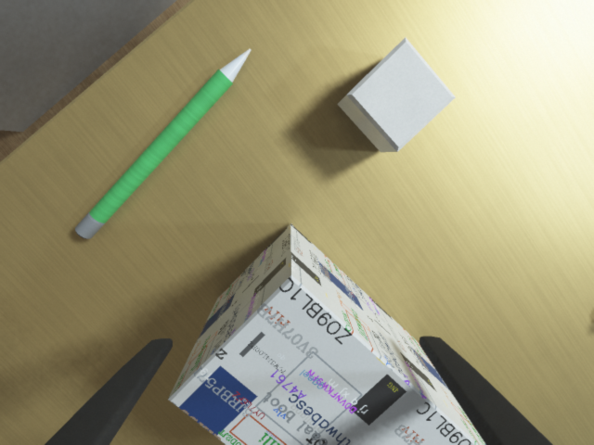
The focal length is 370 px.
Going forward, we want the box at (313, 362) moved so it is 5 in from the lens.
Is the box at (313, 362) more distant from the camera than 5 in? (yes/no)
no
